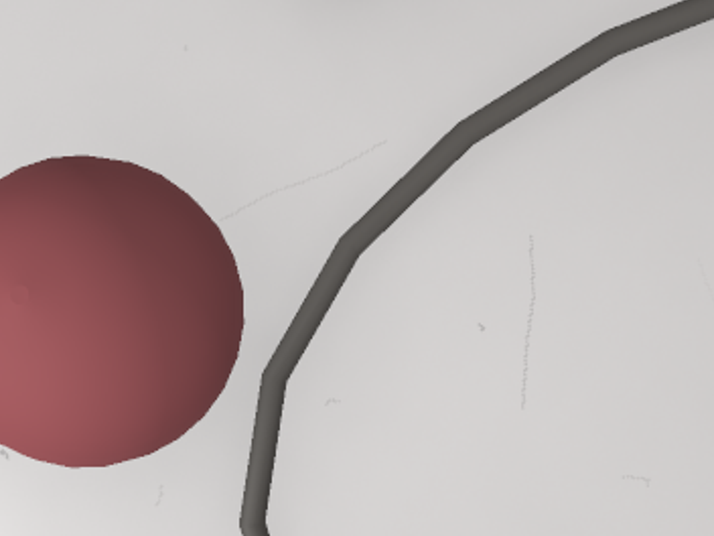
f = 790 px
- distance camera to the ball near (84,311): 0.115m.
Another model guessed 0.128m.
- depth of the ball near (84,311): 0.115m.
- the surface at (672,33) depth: 0.171m.
